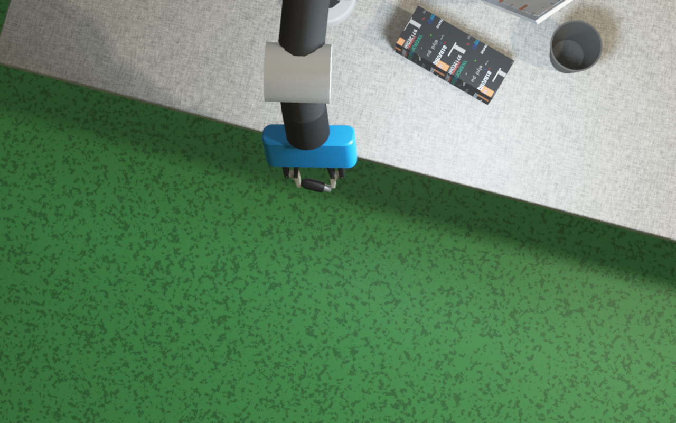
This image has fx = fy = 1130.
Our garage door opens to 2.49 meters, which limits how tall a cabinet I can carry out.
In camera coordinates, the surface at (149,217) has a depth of 2.86 meters.
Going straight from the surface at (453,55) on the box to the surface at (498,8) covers 0.11 meters.
